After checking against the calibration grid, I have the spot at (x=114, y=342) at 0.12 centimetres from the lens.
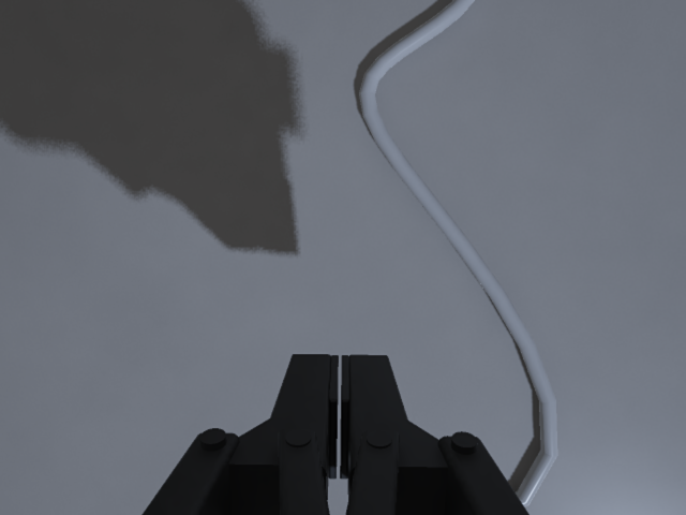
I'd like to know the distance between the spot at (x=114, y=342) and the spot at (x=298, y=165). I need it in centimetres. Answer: ~9.2 centimetres.
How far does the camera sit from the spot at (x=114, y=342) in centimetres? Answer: I think there's been a mix-up: it looks like 19.3 centimetres, not 0.12 centimetres.
